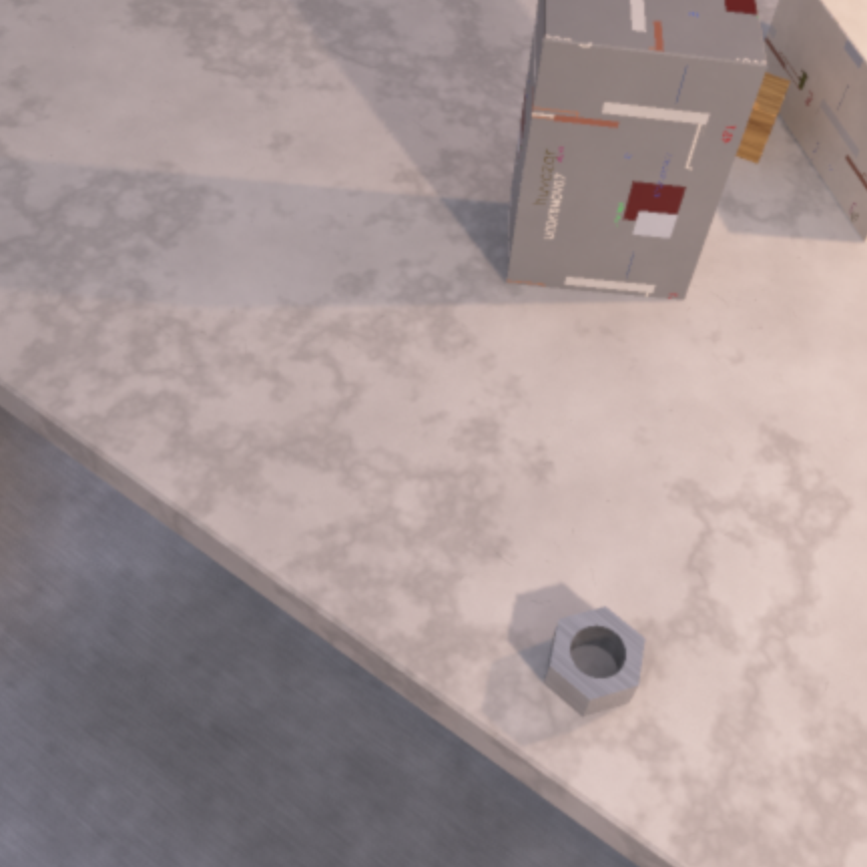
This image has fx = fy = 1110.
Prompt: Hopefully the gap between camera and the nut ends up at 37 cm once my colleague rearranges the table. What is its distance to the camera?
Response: roughly 48.7 cm

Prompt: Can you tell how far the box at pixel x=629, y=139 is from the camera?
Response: roughly 52.3 cm

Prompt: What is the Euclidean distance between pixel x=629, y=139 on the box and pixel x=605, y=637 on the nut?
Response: roughly 23.3 cm

